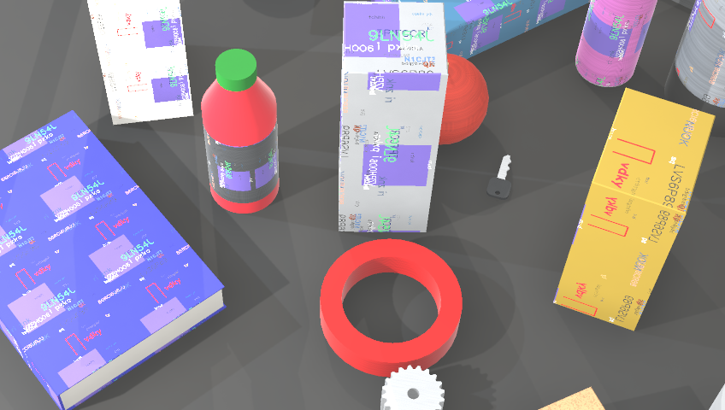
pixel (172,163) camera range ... 106.4 centimetres.
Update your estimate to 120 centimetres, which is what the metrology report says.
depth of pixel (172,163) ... 120 centimetres.
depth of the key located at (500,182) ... 119.7 centimetres.
